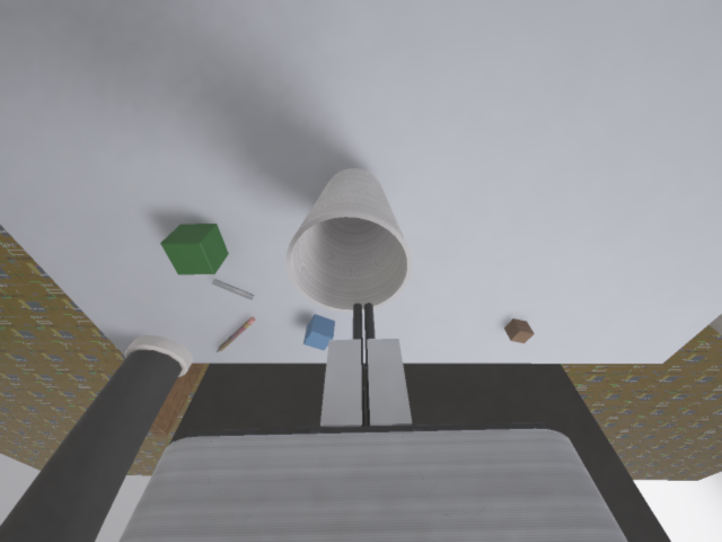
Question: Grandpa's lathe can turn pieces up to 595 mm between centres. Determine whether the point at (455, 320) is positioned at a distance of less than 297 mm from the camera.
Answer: no

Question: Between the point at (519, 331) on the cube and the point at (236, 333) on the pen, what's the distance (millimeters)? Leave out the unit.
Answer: 392

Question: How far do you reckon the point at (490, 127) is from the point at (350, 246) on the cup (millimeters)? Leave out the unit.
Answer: 157

